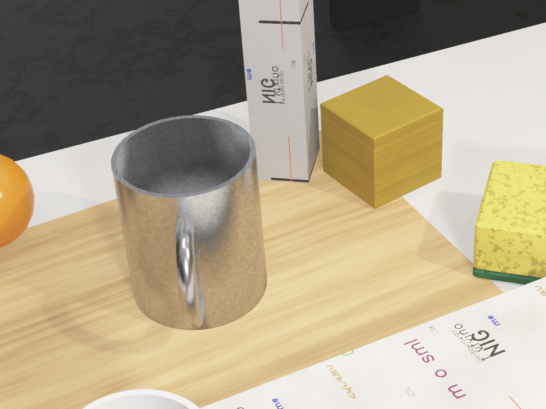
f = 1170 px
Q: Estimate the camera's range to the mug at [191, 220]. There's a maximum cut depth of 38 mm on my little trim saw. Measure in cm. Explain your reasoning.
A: Actual size: about 7.9 cm
Endpoints: (122, 231), (261, 214)
Apparent size = sqrt((261 - 122)^2 + (231 - 214)^2) = 140 px
Distance = focal length * actual size / apparent size = 1170 * 7.9 / 140 = 66.0 cm
